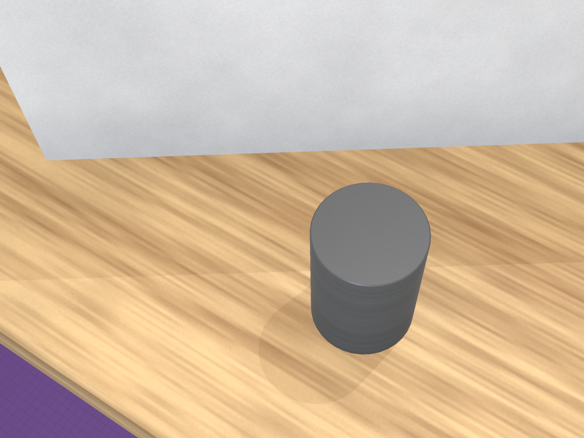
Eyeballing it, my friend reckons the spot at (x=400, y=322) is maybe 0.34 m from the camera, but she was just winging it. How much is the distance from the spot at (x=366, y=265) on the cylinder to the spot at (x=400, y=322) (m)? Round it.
Around 0.04 m, point to point.

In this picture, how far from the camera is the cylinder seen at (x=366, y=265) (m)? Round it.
0.23 m, roughly.

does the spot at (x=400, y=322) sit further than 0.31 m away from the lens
no

